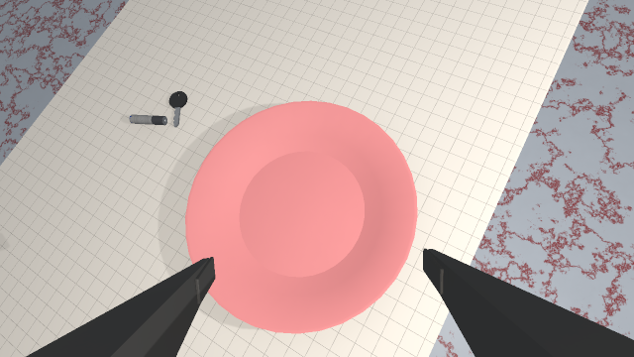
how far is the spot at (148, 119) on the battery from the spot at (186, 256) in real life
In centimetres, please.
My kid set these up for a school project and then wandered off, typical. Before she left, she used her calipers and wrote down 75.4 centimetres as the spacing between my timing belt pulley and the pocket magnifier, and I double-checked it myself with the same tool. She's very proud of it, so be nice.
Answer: The spot at (148, 119) on the battery and the spot at (186, 256) are 16.7 centimeters apart.
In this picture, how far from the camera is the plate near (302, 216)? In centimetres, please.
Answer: The distance from the camera to the plate near (302, 216) is 35.8 centimeters.
